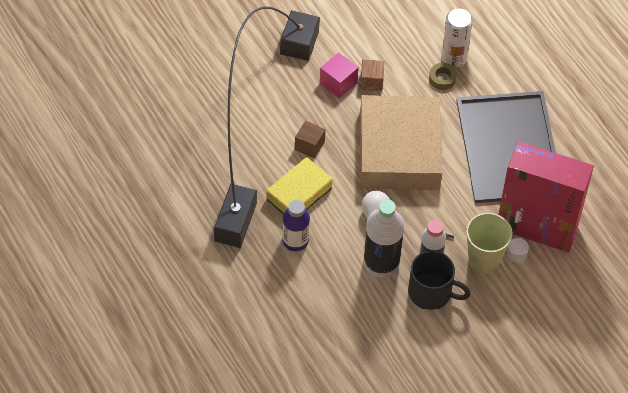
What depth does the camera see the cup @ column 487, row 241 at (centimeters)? Relative to the camera, the cup @ column 487, row 241 sits at a depth of 388 centimetres.
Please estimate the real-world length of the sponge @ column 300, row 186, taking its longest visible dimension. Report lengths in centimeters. The longest visible dimension of the sponge @ column 300, row 186 is 12 centimetres.
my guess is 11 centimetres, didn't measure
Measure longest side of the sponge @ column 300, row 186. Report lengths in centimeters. The true length of the sponge @ column 300, row 186, not its pixel size, is 12 centimetres.
